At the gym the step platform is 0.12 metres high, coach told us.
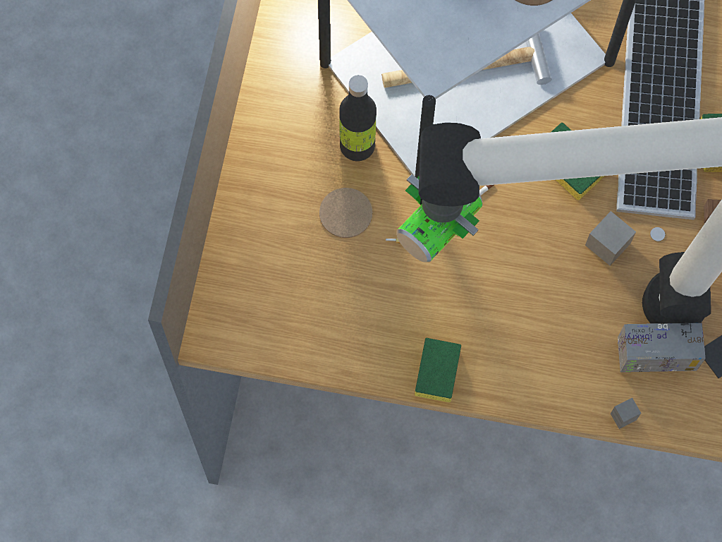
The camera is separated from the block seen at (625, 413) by 2.52 metres.
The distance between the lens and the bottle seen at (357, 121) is 2.57 metres.
